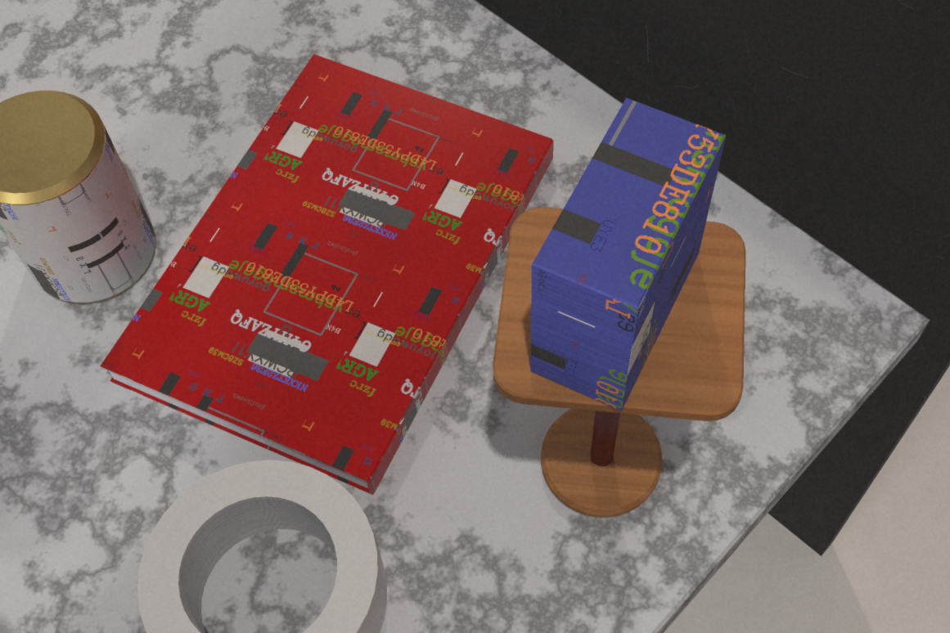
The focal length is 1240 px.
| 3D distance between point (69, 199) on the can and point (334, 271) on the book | 14.9 centimeters |
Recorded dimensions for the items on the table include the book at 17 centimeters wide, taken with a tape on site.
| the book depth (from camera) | 71 centimeters |
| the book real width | 17 centimeters |
